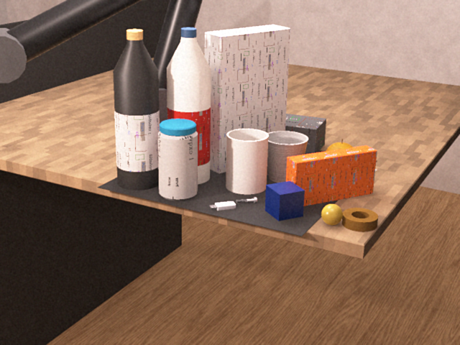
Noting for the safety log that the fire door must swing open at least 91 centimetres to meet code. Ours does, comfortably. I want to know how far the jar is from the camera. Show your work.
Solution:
Actual span ≈ 15.8 cm
Endpoints: (177, 118), (177, 200)
Span in the image = 200 − 118 = 82 px
Focal length ≈ 700 px
Depth = focal length × actual span ÷ span in the image = 700 × 15.8 ÷ 82 = 134.9 cm
